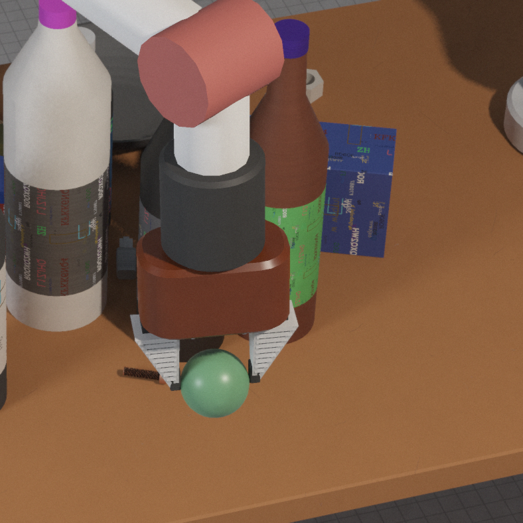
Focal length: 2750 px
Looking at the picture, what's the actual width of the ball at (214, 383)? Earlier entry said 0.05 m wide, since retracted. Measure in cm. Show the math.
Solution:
Distance from the camera ≈ 183.7 cm
Opposite edges: (180, 383), (249, 383)
Span in the image = 249 − 180 = 69 px
Actual span = distance from the camera × span in the image / focal length = 183.7 × 69 / 2750 = 4.6 cm
